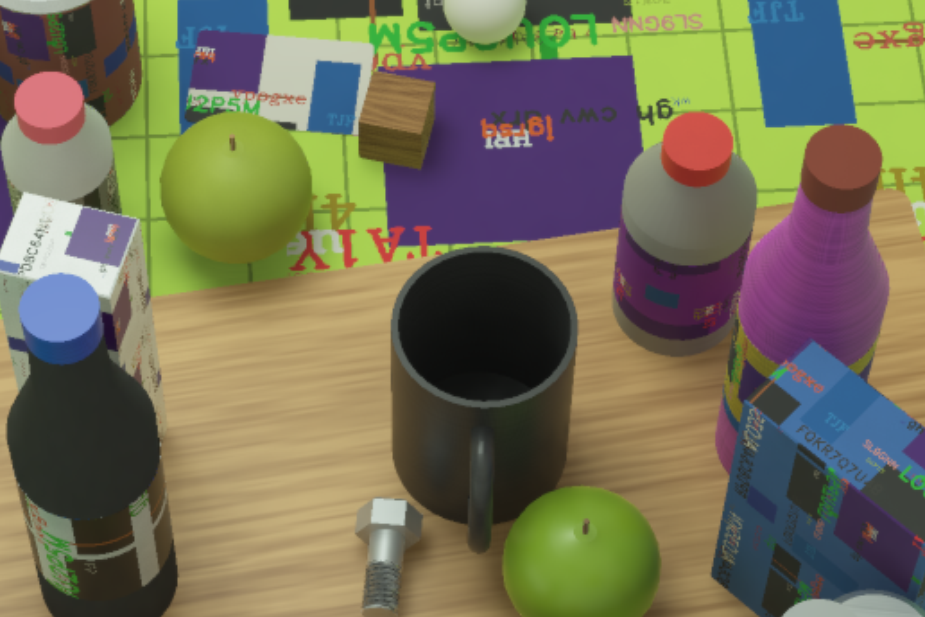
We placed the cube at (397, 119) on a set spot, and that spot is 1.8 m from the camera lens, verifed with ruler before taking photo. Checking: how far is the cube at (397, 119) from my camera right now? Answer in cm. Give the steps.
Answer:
Depth = 180.0 cm (given)
So the depth is 180.0 cm.
